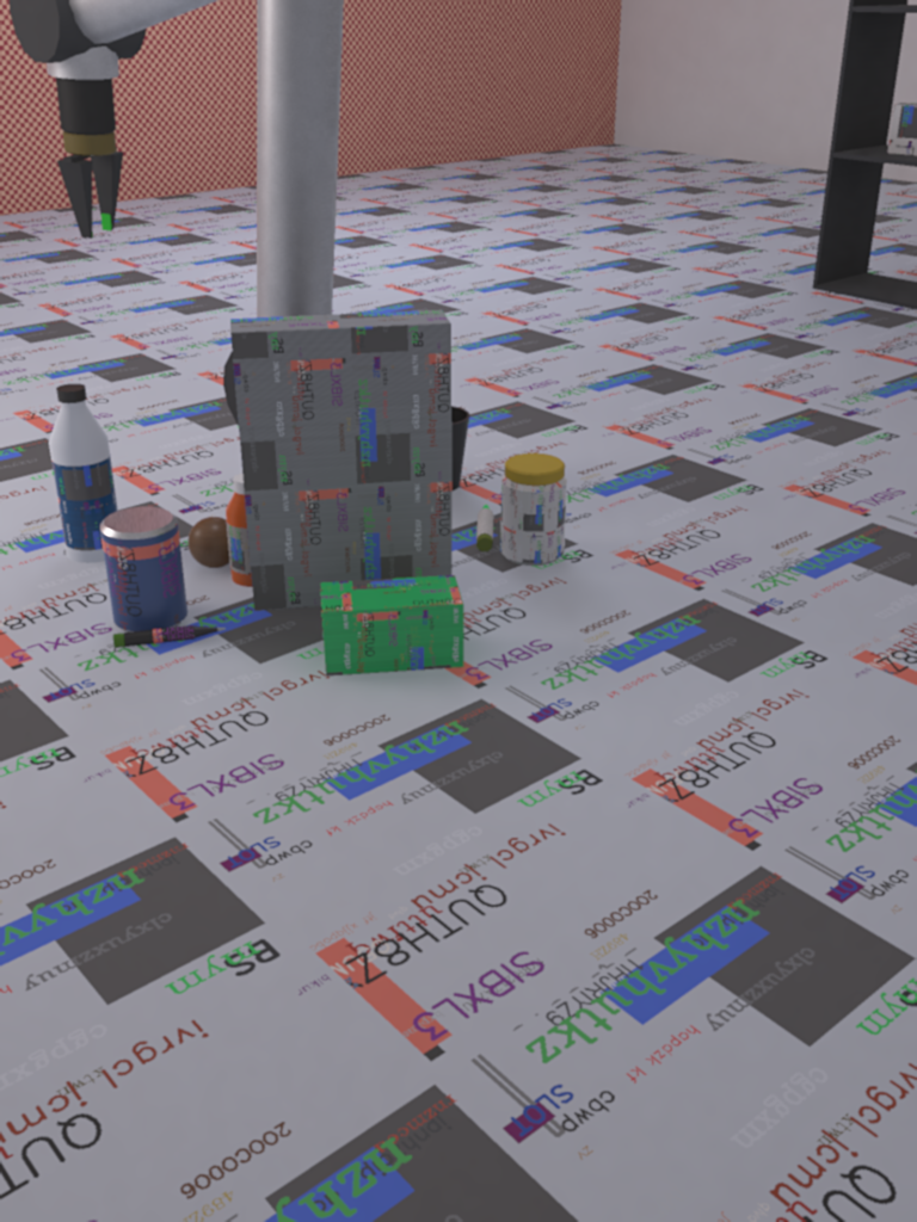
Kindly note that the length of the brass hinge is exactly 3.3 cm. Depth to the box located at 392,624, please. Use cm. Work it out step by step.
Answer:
True span ≈ 12.9 cm
Edges: (322, 629), (462, 620)
Apparent span = √((462 − 322)² + (629 − 620)²) = 140 px
Focal length ≈ 1240 px
Depth = focal length × true span ÷ apparent span = 1240 × 12.9 ÷ 140 = 114.3 cm
